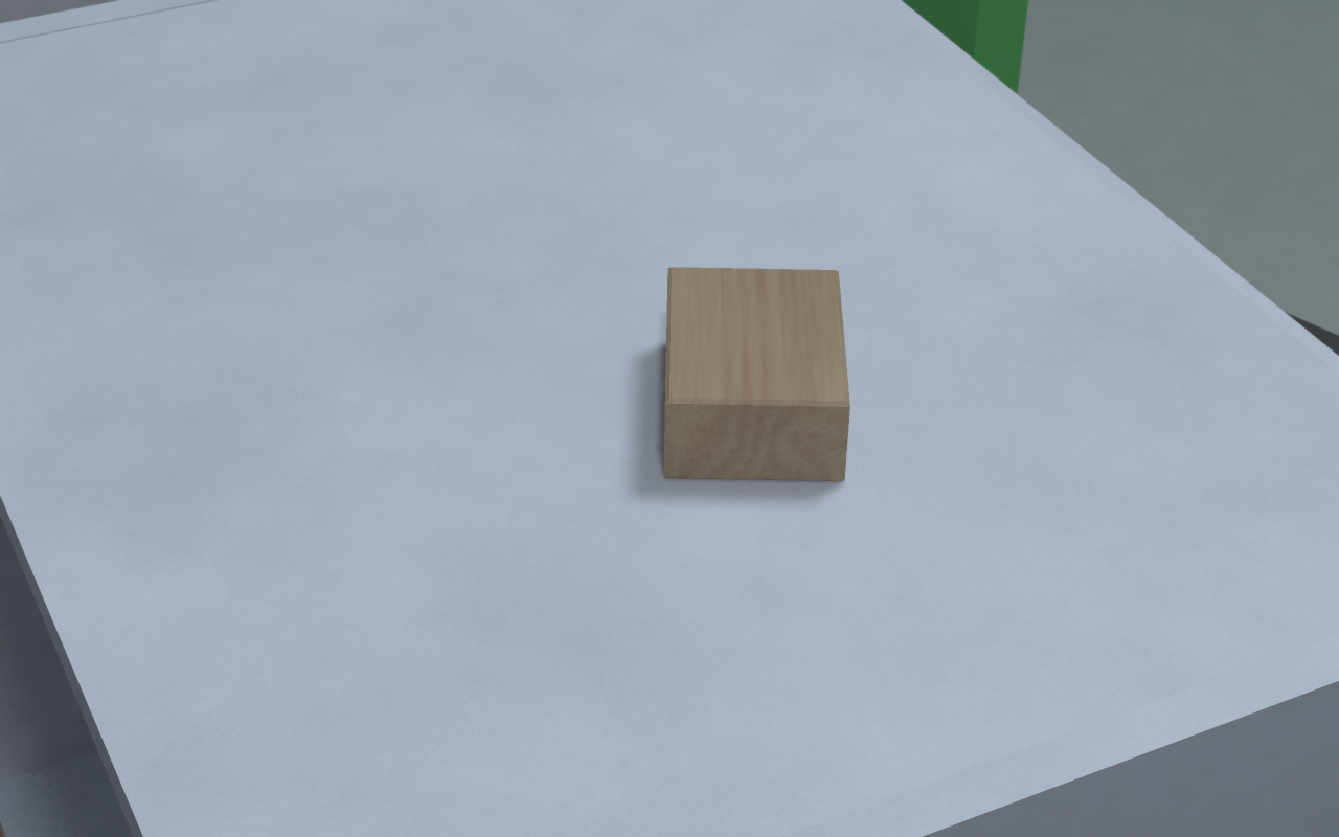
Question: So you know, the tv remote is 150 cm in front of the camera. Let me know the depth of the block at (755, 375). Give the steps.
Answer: True size: about 3.3 cm
Edges: (665, 372), (846, 375)
Size in pixels = sqrt((846 - 665)^2 + (375 - 372)^2) = 181 px
Focal length: about 2330 px
Depth = focal length * true size / size in pixels = 2330 * 3.3 / 181 = 42.5 cm
